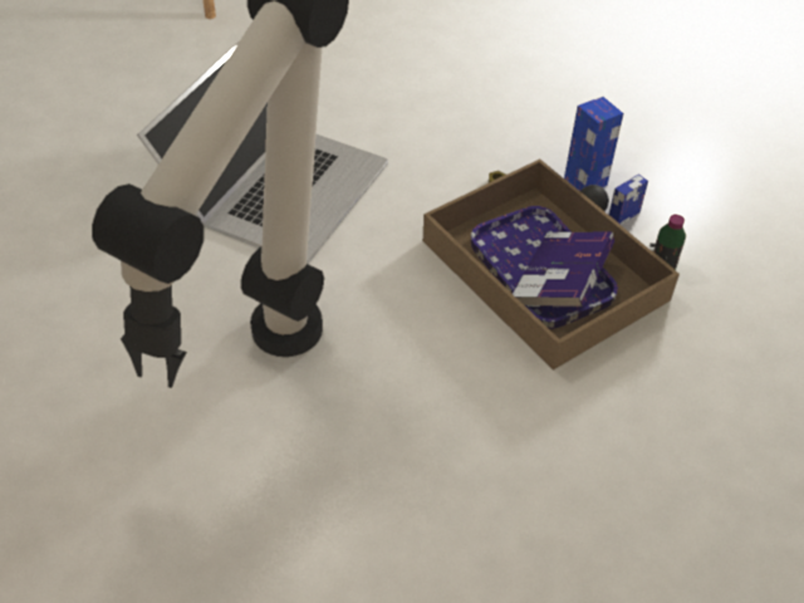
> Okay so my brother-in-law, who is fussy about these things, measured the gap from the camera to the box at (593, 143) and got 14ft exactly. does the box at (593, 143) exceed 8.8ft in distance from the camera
yes
